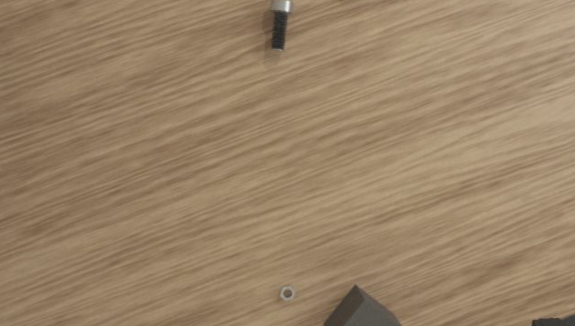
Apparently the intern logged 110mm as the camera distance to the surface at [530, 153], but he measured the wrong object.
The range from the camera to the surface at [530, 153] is 439mm.
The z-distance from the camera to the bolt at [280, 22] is 408mm.
